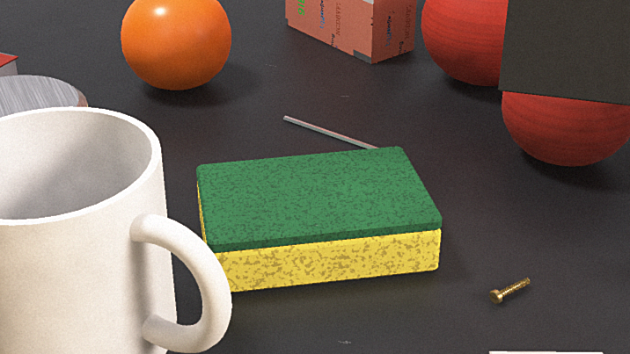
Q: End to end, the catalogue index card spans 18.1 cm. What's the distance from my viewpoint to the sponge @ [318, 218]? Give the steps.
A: Actual size ≈ 10.1 cm
Endpoints: (201, 230), (435, 206)
Size in pixels = √((435 − 201)² + (230 − 206)²) = 235 px
Focal length ≈ 890 px
Distance from the camera = focal length × actual size ÷ size in pixels = 890 × 10.1 ÷ 235 = 38.3 cm
